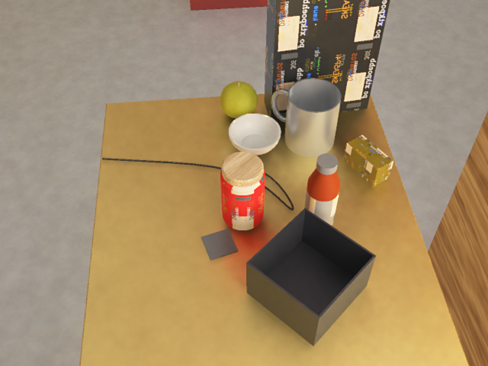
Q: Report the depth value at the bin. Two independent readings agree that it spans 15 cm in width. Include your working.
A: Physical span = 15.0 cm (your figure)
Opposite edges: (269, 241), (349, 305)
Span in pixels = sqrt((349 - 269)^2 + (305 - 241)^2) = 102 px
Focal length ≈ 570 px
Distance = focal length * physical span / span in pixels = 570 * 15.0 / 102 = 83.8 cm
